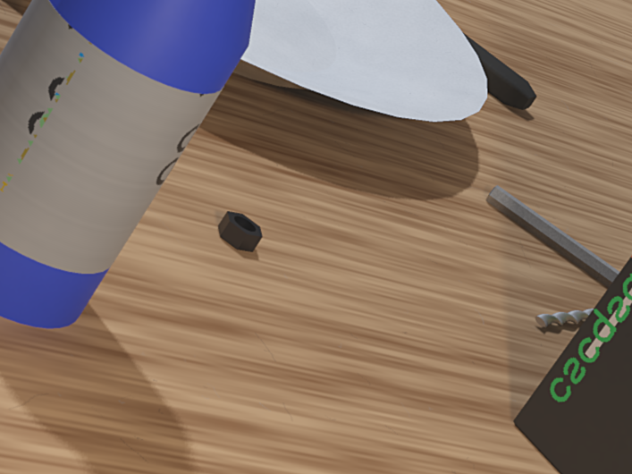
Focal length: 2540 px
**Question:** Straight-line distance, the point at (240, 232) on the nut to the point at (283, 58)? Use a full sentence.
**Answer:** The direct distance between the point at (240, 232) on the nut and the point at (283, 58) works out to 0.146 m.

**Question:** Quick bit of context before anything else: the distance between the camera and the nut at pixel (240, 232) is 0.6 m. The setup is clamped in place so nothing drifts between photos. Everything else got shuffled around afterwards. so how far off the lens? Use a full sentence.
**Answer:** Seen from the camera, the nut at pixel (240, 232) lies at a depth of 0.6 m.

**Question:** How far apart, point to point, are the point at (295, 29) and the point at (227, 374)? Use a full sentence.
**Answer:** The straight-line distance between the point at (295, 29) and the point at (227, 374) is 0.237 m.

